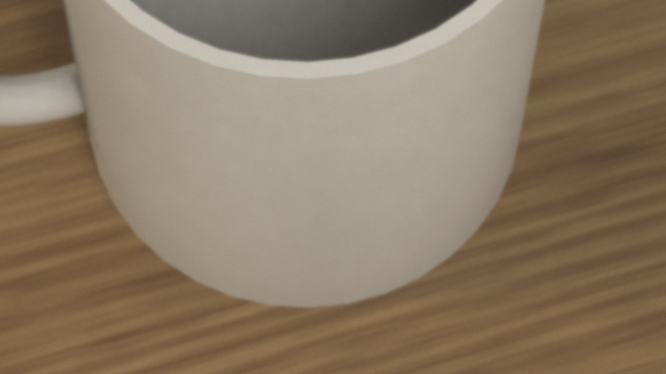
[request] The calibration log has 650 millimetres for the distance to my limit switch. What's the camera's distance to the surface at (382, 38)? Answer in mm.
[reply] 544 millimetres
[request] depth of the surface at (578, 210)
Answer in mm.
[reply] 534 millimetres
